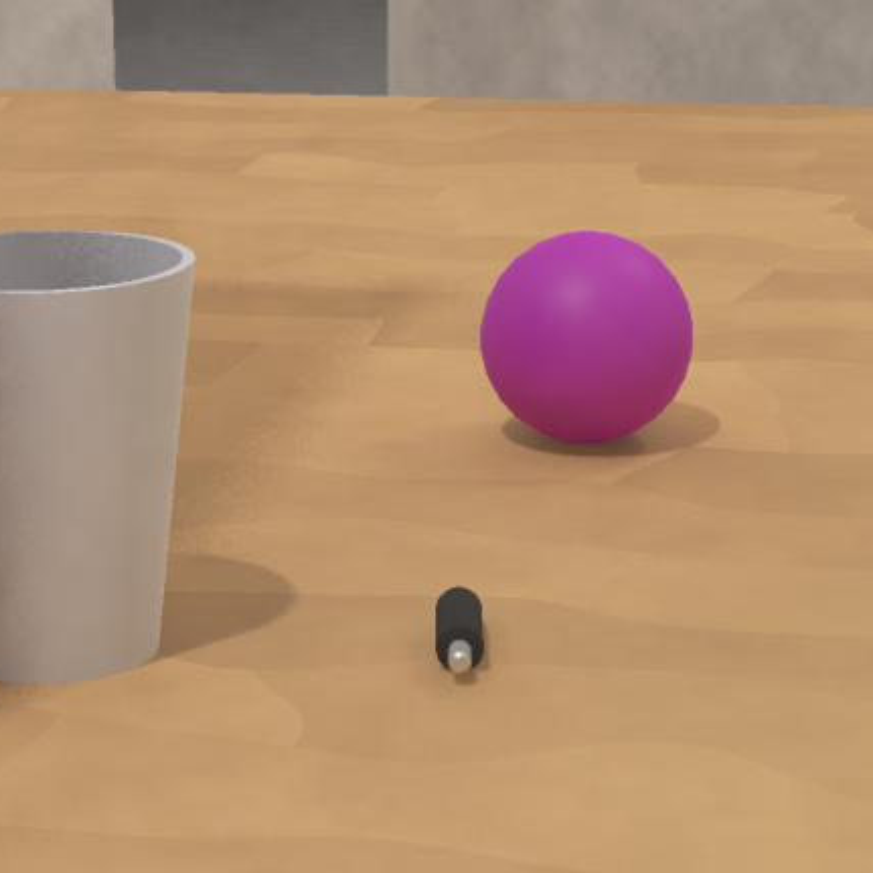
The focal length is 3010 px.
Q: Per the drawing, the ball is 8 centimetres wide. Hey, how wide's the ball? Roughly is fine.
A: 8 centimetres
